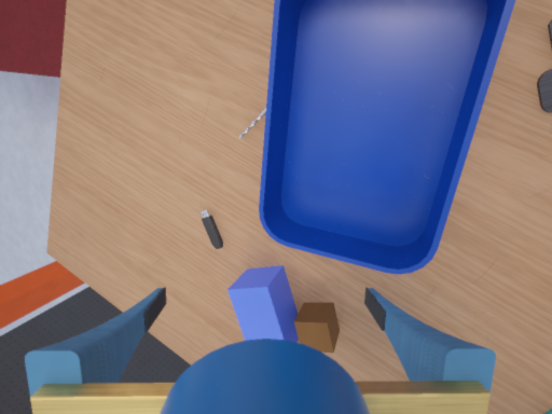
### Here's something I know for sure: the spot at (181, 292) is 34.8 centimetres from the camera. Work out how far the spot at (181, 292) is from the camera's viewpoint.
34.8 centimetres

